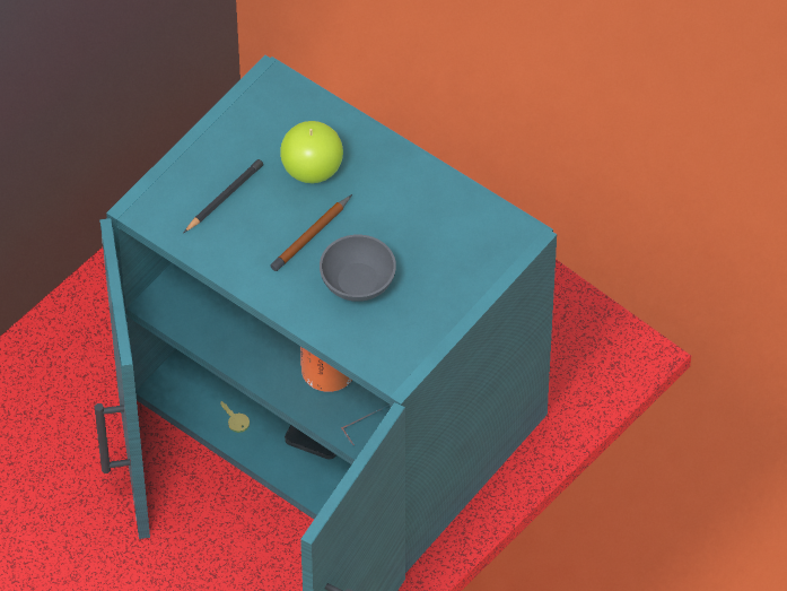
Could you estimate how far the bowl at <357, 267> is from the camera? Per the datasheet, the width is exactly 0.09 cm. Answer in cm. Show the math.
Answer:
0.09 cm can't be right, so I'll go by the picture.
True size: about 8.8 cm
Opposite edges: (320, 268), (395, 268)
Apparent size = 395 - 320 = 75 px
Focal length: about 3930 px
Depth = focal length * true size / apparent size = 3930 * 8.8 / 75 = 461.1 cm
